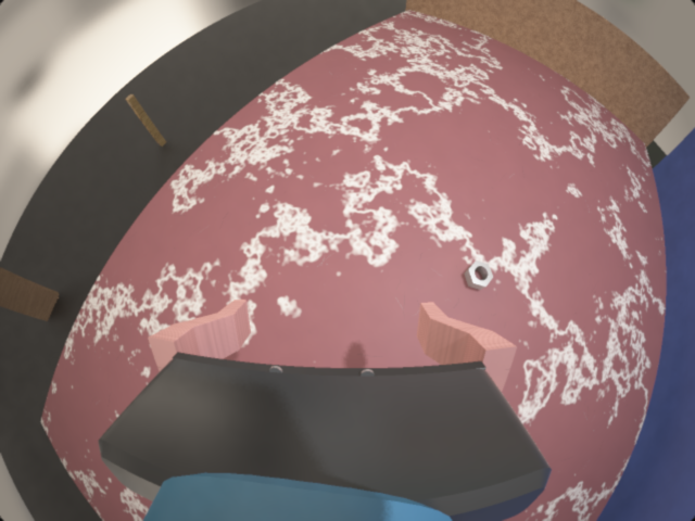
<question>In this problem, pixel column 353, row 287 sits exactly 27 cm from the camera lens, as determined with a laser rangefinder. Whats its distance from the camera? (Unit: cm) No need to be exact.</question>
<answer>27 cm</answer>
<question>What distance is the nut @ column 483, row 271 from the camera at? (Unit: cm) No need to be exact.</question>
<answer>~26 cm</answer>
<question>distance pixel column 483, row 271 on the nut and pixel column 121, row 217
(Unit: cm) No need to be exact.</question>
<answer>~219 cm</answer>
